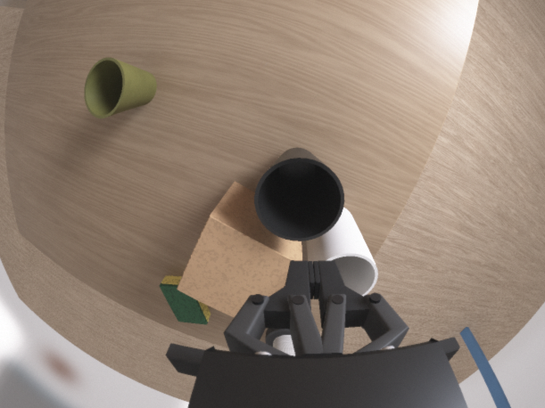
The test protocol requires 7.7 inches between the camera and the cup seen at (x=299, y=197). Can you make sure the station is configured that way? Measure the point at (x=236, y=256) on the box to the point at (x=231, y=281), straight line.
Looks like 1.3 inches.

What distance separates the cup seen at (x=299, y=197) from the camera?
I'd say 9.9 inches.

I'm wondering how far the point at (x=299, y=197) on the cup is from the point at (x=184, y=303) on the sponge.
Close to 10.7 inches.

